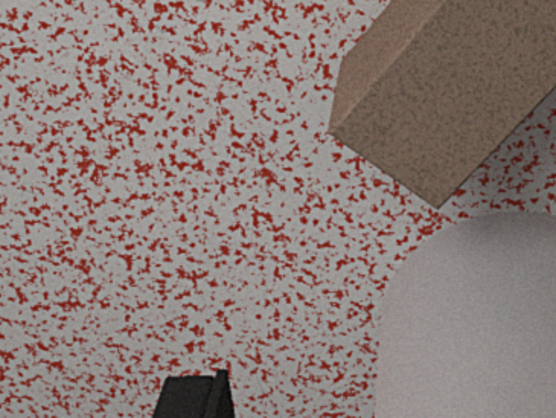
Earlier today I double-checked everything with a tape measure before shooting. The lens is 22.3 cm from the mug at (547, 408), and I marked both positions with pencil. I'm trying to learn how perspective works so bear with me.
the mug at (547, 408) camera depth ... 22.3 cm
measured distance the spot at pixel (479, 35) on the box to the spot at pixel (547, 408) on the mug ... 9.2 cm
